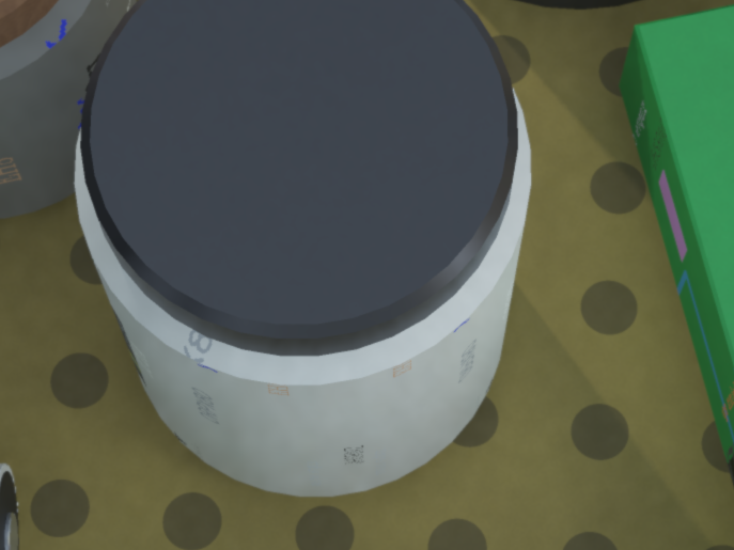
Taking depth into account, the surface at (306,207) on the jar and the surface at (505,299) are 6.4 cm apart.
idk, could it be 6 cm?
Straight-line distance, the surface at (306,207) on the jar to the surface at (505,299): 6.4 cm.
